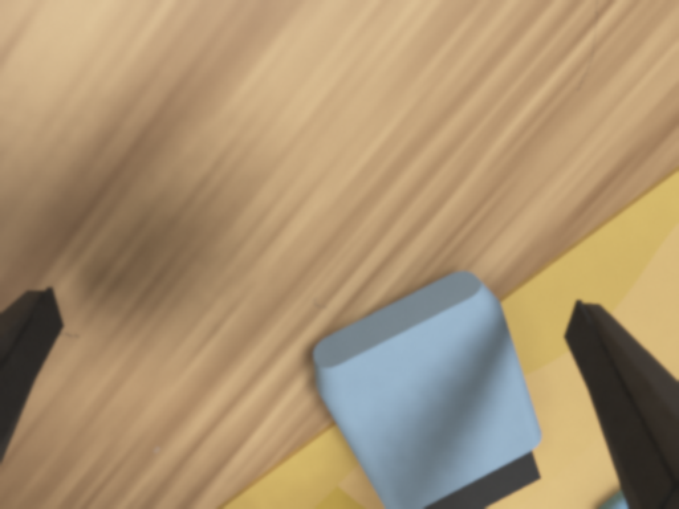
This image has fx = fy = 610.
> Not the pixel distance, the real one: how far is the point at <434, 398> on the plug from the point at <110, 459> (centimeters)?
5.8
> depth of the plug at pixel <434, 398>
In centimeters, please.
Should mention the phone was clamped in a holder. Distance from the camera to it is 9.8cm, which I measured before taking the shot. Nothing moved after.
9.8
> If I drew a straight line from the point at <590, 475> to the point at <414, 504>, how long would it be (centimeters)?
4.8
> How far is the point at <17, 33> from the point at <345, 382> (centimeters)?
6.3
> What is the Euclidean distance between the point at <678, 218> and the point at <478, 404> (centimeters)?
4.8
